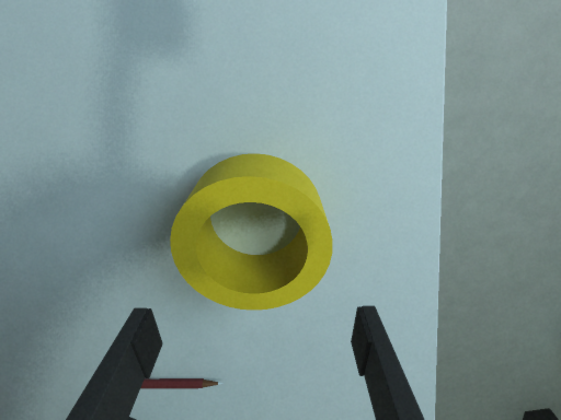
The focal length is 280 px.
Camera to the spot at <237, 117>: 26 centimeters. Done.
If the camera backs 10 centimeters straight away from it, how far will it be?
36 centimeters.
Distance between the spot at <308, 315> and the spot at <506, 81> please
About 141.3 centimeters.
